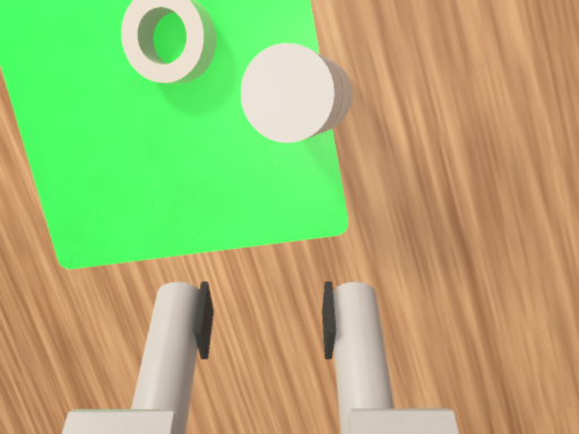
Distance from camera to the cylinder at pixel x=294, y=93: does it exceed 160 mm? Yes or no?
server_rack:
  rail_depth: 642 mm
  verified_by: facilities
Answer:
Yes
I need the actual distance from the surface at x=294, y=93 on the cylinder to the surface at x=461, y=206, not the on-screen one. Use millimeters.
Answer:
128 mm
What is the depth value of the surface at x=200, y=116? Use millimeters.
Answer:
310 mm
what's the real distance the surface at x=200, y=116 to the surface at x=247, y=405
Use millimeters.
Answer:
208 mm
